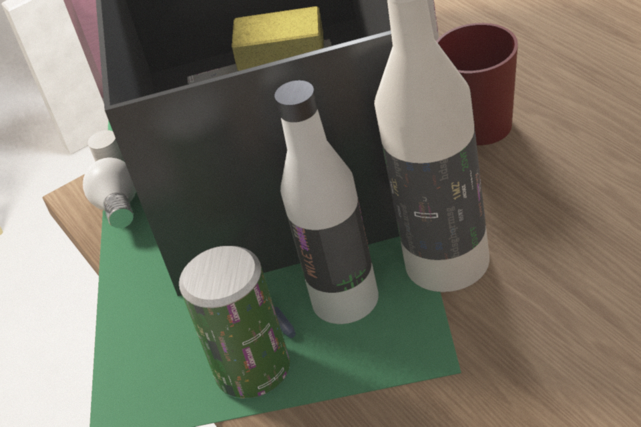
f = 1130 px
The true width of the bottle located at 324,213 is 5.8 cm.
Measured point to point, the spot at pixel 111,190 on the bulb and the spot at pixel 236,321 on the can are 29.8 cm apart.
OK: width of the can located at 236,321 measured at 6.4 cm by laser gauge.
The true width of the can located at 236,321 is 6.4 cm.
